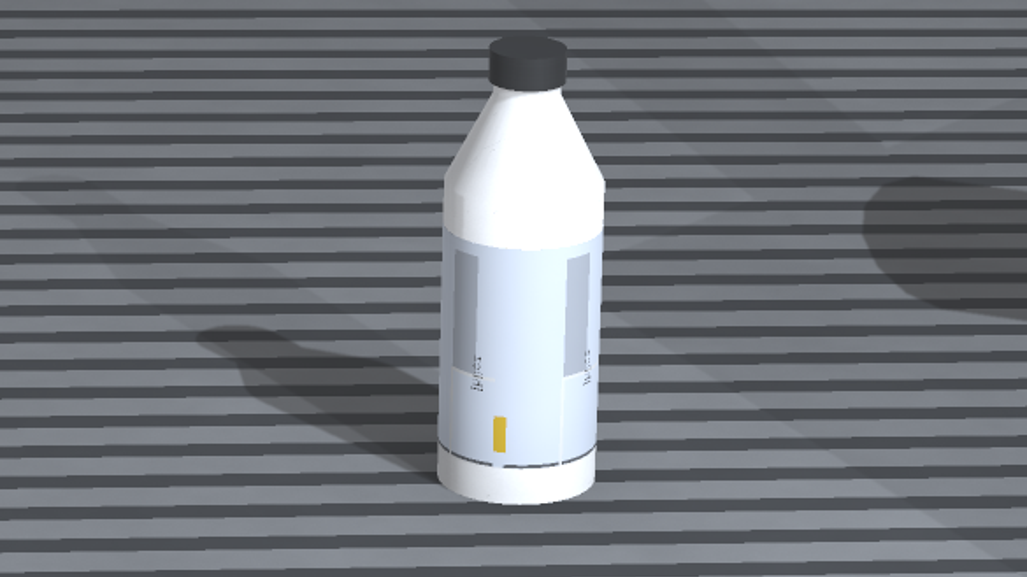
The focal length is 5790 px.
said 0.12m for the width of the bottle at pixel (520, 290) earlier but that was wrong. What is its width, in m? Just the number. 0.06
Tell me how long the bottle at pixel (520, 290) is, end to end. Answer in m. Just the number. 0.18
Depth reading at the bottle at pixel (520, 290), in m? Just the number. 2.22
